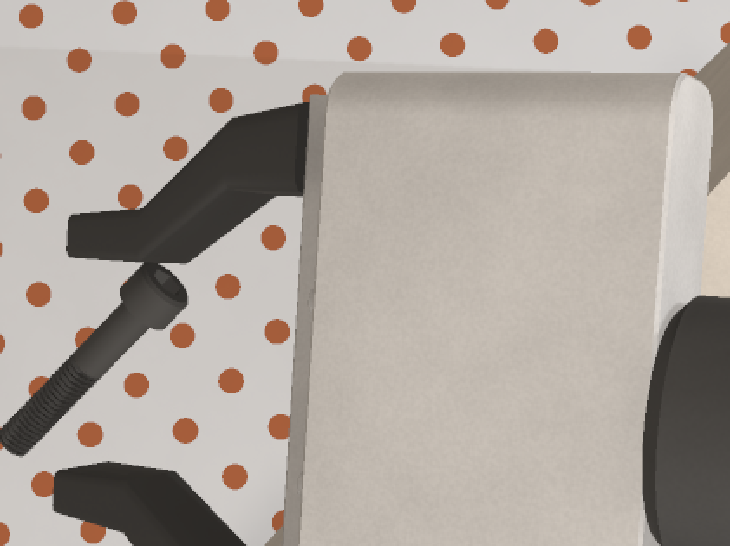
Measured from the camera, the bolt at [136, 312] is 11.8 inches away.
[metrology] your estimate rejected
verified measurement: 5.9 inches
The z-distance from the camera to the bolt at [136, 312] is 5.9 inches.
